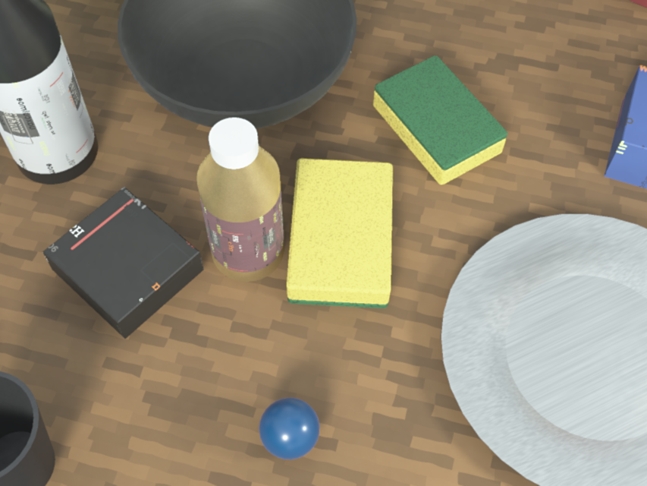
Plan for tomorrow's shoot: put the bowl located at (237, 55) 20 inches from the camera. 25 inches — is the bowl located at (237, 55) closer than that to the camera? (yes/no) No.
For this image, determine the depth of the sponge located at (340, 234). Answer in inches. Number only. 25
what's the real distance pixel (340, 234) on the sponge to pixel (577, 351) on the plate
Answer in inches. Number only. 7
